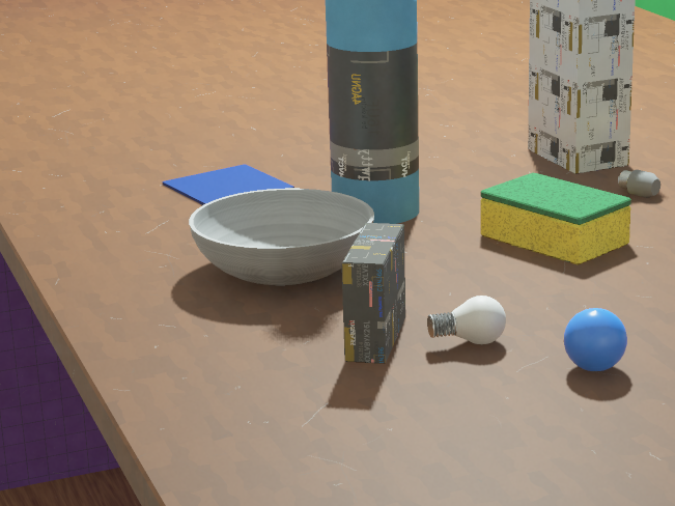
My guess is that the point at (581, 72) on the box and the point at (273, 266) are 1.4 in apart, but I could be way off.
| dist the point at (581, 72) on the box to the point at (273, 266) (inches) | 16.2 |
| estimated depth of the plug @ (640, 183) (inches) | 56.6 |
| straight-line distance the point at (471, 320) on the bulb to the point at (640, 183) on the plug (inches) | 14.4 |
